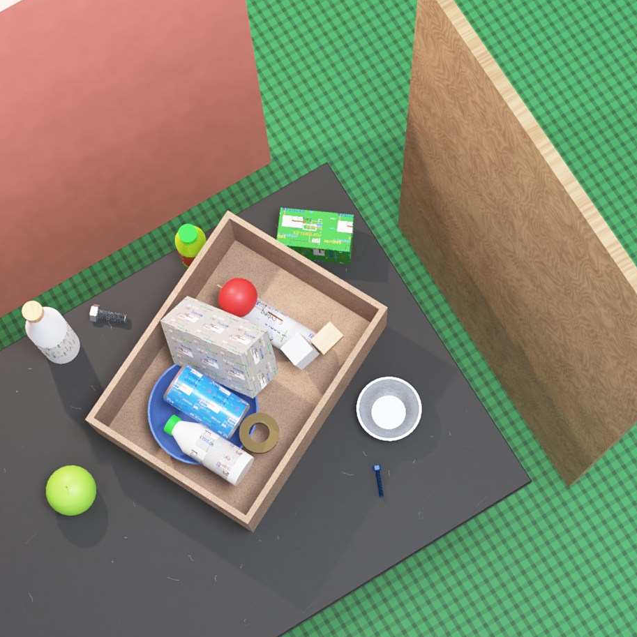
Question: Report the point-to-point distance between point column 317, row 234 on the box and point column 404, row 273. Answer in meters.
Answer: 0.76 m

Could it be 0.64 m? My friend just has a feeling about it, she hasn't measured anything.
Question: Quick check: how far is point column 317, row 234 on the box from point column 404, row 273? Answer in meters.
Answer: 0.76 m

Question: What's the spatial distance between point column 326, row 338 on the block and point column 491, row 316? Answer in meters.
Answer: 0.55 m

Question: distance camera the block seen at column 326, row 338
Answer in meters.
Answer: 2.36 m

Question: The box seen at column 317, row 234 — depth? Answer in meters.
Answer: 2.41 m

